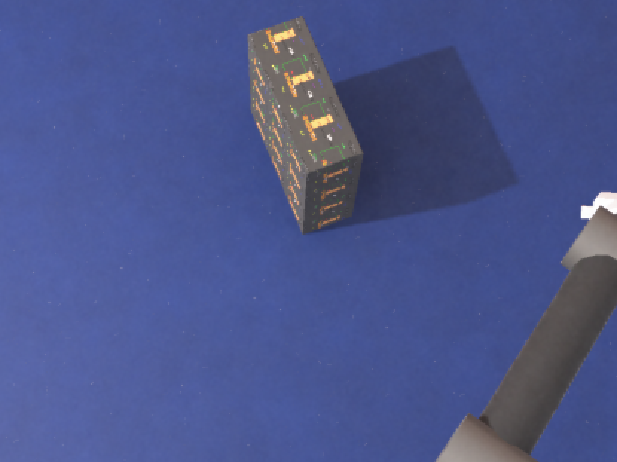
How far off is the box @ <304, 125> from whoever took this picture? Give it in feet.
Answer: 4.2 ft
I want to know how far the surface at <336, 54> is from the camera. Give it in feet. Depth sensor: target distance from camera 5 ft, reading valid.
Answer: 5 ft
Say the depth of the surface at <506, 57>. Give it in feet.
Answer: 5 ft
